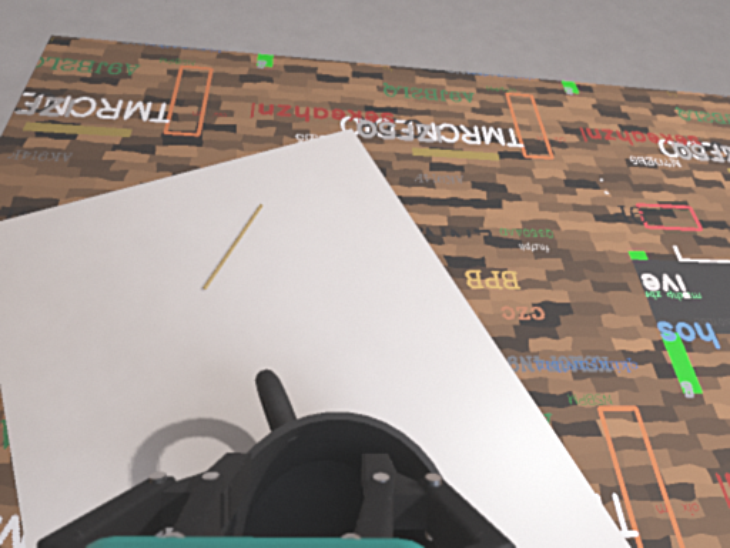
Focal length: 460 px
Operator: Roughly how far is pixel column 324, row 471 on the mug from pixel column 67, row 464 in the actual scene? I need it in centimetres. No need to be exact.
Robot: Approximately 14 cm
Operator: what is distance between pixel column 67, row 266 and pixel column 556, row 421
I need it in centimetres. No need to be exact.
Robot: Approximately 34 cm
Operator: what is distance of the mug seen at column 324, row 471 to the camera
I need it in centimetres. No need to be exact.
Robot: Approximately 26 cm
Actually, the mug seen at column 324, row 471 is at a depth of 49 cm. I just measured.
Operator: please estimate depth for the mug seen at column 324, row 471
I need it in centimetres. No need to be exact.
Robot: 49 cm
